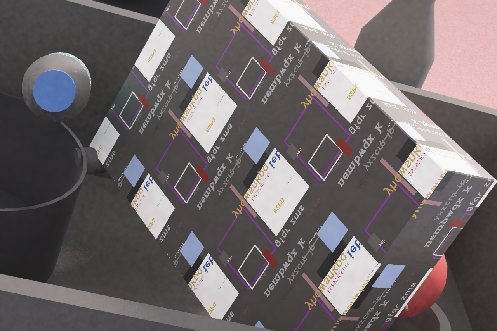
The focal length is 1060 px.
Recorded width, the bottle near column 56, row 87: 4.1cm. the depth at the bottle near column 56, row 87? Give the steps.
True span = 4.1 cm (given)
Opposite edges: (23, 96), (90, 79)
Apparent span = √((90 - 23)² + (96 - 79)²) = 69 px
Distance = focal length · true span / apparent span = 1060 · 4.1 / 69 = 63.0 cm
